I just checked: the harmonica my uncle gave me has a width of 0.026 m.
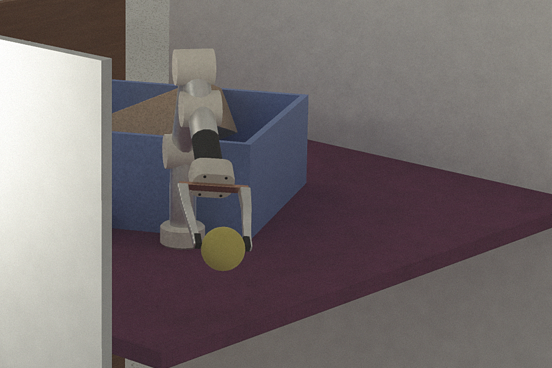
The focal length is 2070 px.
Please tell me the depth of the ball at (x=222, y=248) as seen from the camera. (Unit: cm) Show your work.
True span ≈ 6.5 cm
Edges: (201, 248), (244, 248)
Span in pixels = 244 - 201 = 43 px
Distance = focal length × true span / span in pixels = 2070 × 6.5 / 43 = 312.9 cm
